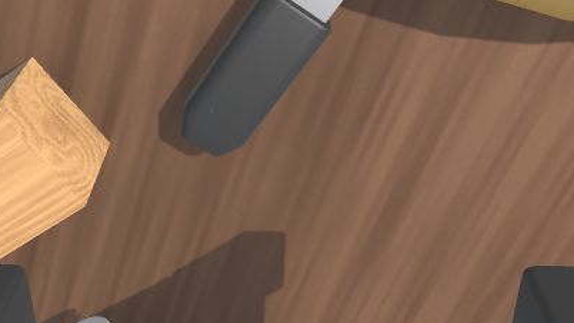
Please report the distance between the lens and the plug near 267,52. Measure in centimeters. 15.4
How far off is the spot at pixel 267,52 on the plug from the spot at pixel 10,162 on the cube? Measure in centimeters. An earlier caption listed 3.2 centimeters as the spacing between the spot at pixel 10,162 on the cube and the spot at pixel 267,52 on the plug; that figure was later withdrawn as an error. 5.7
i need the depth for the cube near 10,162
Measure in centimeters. 14.7
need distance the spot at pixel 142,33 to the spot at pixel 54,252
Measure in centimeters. 6.7
